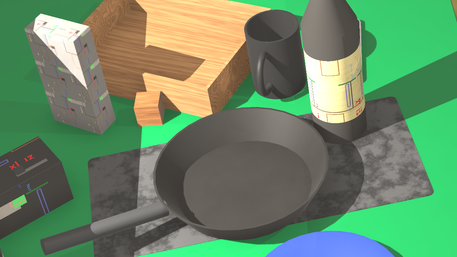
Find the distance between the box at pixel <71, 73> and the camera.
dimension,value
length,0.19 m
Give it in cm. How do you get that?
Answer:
Real size ≈ 19.0 cm (from the question)
Opposite edges: (53, 16), (91, 131)
Apparent size = √((91 − 53)² + (131 − 16)²) = 121 px
Focal length ≈ 1130 px
Depth = focal length × real size ÷ apparent size = 1130 × 19.0 ÷ 121 = 177.4 cm
